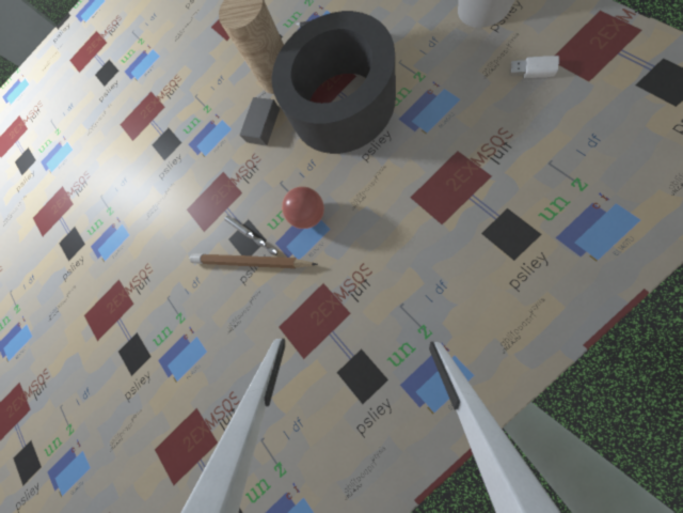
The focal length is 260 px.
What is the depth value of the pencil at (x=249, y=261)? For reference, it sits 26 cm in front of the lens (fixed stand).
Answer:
26 cm
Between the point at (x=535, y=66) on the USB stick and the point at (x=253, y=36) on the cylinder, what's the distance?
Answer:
26 cm
